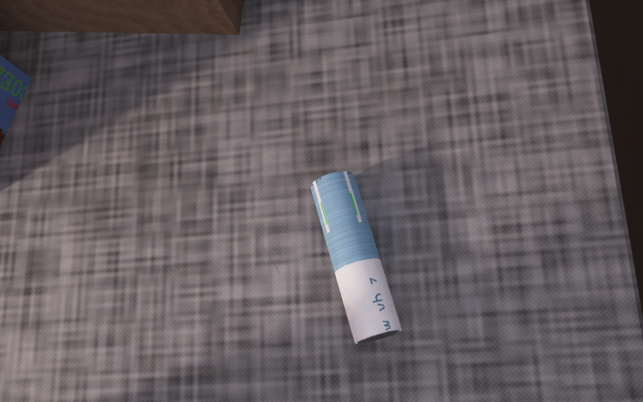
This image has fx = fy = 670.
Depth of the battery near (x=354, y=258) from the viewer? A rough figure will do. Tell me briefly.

In camera coordinates, the battery near (x=354, y=258) has a depth of 25 centimetres.

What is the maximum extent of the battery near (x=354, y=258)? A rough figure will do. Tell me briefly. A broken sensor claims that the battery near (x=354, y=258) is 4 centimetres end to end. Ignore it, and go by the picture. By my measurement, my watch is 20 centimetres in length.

The span of the battery near (x=354, y=258) along its longest direction is 7 centimetres.

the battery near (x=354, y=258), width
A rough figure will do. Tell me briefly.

The physical width of the battery near (x=354, y=258) comes out to 2 centimetres.

